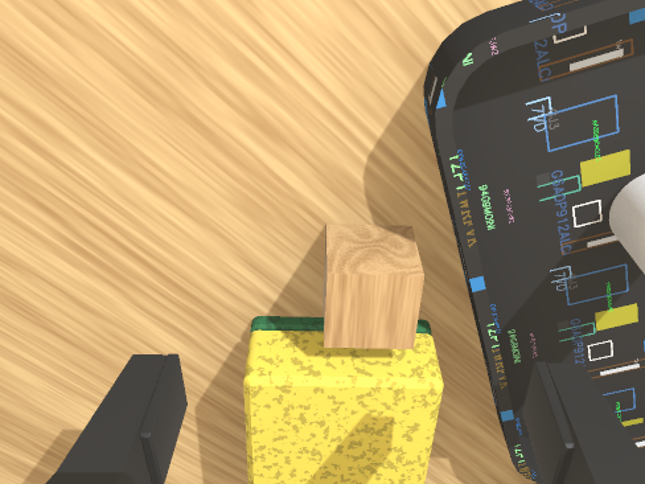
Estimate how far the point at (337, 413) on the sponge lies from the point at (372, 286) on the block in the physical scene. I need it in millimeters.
45
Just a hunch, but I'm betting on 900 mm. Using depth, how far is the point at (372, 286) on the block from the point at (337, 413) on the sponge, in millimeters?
45
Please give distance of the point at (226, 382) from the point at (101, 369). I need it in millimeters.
43
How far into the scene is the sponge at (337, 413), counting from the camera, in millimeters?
184
